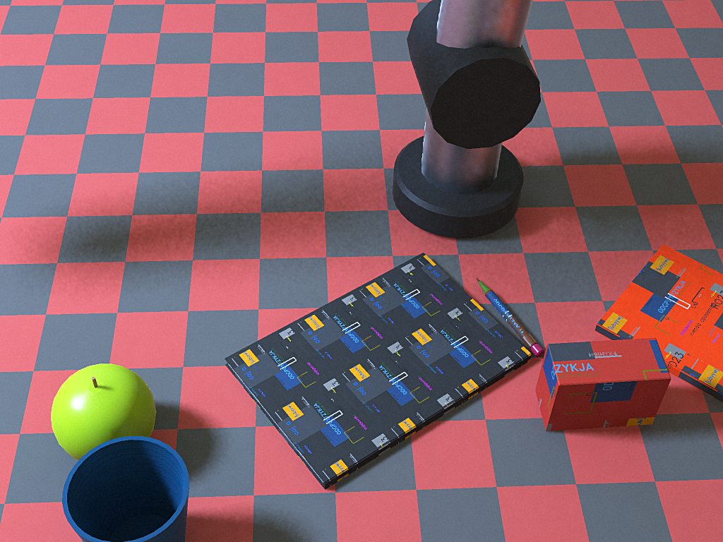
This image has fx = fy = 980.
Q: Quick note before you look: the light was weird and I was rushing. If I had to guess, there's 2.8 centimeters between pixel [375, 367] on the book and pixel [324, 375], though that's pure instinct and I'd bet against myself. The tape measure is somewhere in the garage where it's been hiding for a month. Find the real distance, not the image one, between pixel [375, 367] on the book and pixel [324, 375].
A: 4.2 centimeters
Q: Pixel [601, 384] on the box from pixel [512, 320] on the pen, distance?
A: 12.4 centimeters
